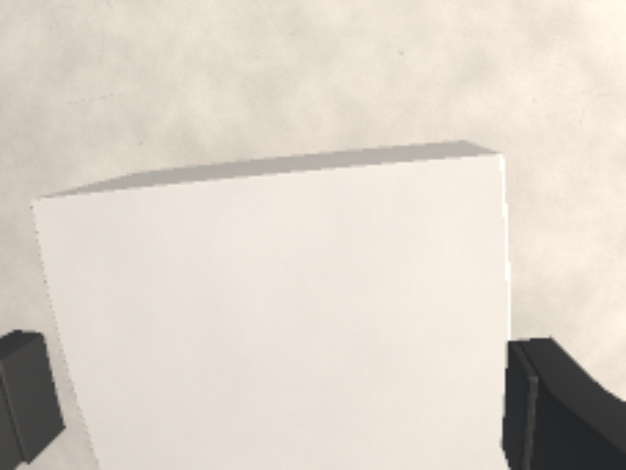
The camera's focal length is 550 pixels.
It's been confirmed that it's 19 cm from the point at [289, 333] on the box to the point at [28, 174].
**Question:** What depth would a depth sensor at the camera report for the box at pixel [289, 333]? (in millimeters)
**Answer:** ~169 millimetres.

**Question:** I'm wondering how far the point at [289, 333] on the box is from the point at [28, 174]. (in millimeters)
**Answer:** 190 millimetres.

